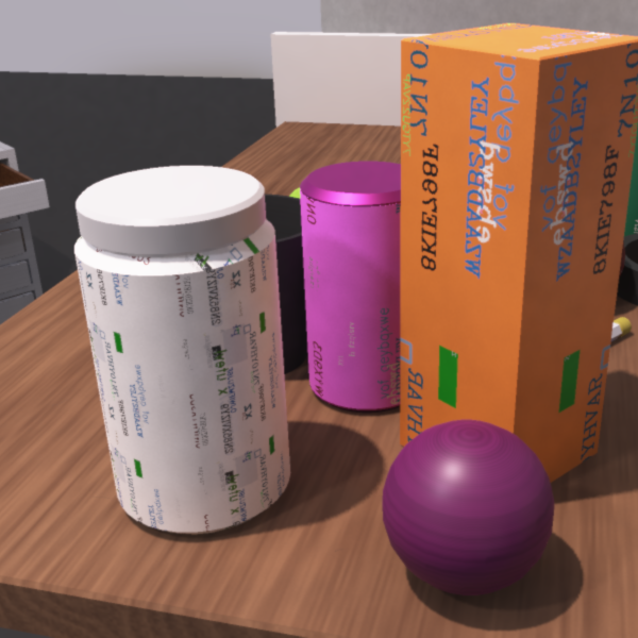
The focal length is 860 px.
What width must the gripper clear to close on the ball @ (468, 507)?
0.063 m.

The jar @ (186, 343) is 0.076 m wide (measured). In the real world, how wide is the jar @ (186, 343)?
0.076 m.

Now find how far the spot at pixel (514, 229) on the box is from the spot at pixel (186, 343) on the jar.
0.133 m.

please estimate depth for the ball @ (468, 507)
0.303 m.

